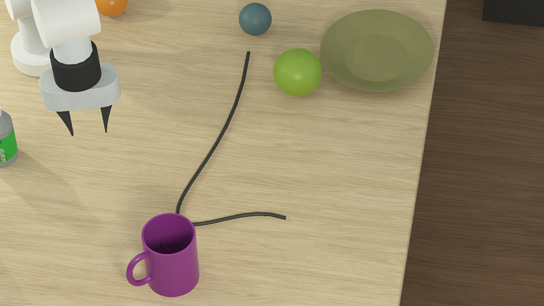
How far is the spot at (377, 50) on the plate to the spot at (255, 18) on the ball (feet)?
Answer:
0.7 feet.
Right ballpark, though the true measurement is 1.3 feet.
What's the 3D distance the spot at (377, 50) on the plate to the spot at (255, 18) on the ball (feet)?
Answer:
1.3 feet.
